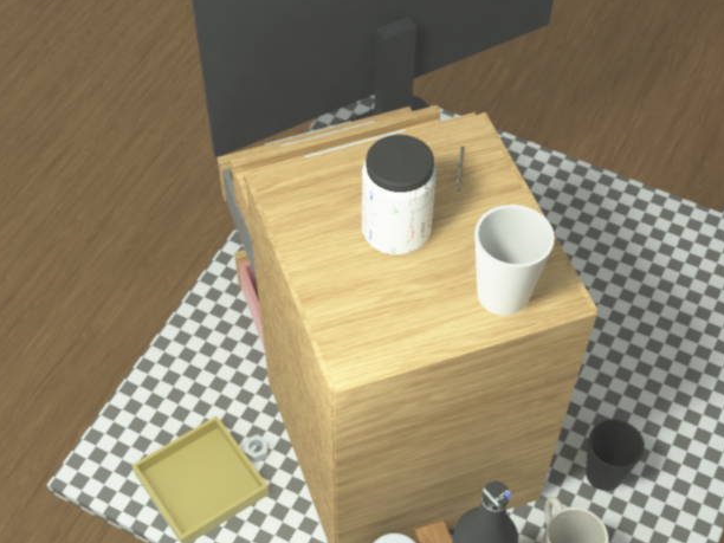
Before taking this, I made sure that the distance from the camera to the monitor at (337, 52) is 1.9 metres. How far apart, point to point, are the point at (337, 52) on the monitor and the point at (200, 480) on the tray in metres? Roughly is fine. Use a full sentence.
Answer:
Taking depth into account, the point at (337, 52) on the monitor and the point at (200, 480) on the tray are 0.7 metres apart.
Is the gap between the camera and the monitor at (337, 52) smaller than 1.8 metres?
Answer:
no
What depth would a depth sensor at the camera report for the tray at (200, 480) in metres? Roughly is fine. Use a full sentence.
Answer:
In camera coordinates, the tray at (200, 480) has a depth of 1.8 metres.
